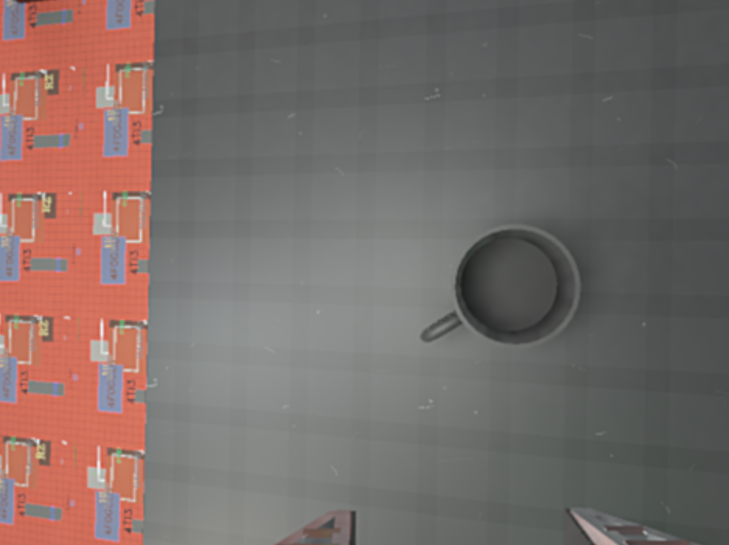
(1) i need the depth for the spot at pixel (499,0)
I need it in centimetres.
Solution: approx. 44.5cm
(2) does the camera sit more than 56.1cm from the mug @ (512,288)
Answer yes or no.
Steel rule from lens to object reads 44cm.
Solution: no
